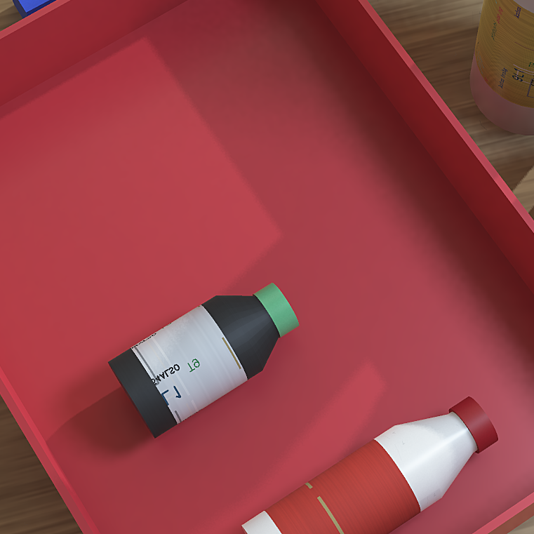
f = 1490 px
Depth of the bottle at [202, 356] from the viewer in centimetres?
Approx. 83.5 cm.
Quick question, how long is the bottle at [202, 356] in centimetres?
Approx. 10.6 cm.
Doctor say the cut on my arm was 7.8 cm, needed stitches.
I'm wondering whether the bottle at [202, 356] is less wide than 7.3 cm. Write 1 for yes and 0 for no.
1
